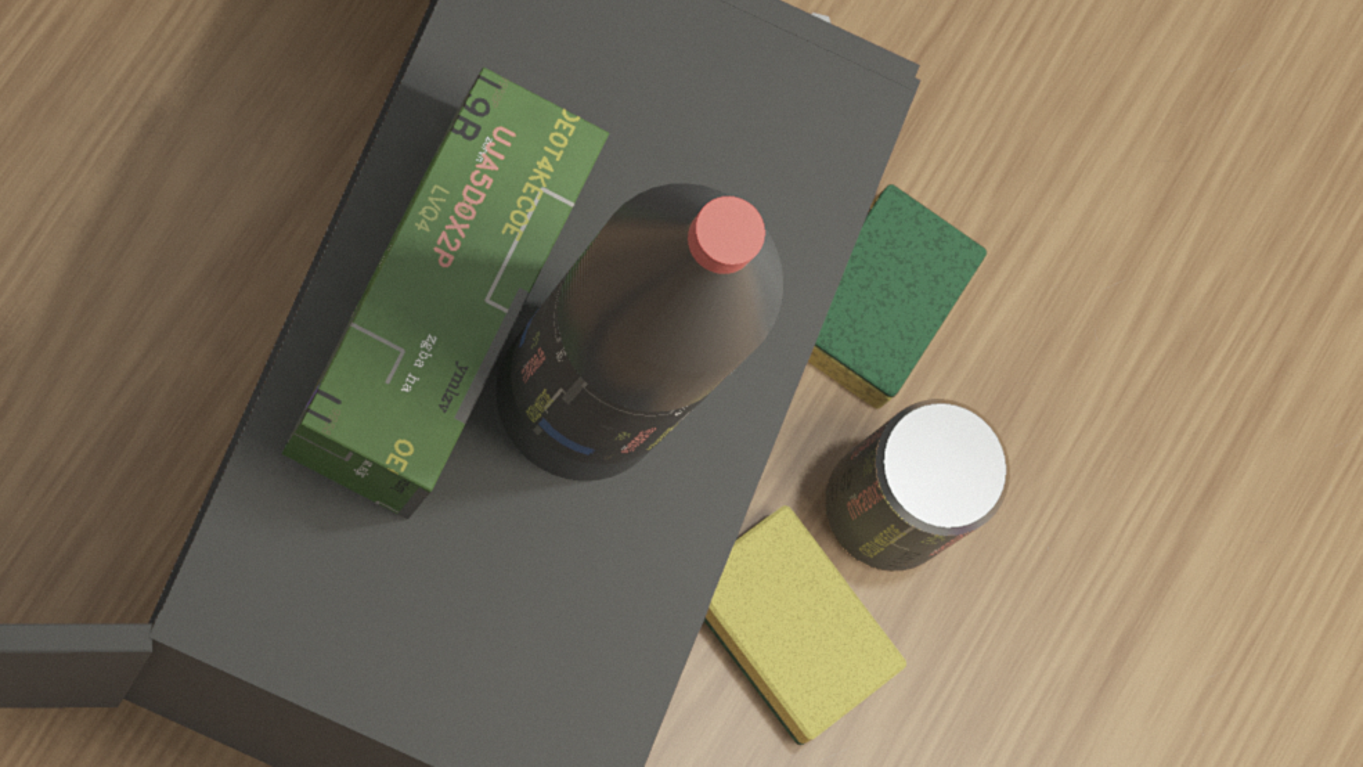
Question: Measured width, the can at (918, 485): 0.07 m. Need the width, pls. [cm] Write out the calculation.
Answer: Actual size ~ 7.0 cm (from the question)
So the width is 7.0 cm.
